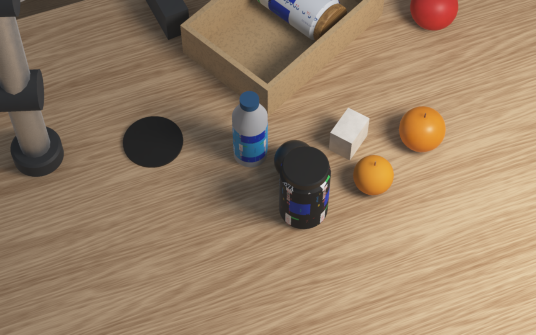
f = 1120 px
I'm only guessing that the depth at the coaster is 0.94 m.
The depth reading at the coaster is 1.85 m.
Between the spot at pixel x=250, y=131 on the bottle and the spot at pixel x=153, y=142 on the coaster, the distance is 0.2 m.
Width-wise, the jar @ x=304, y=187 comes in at 0.07 m.
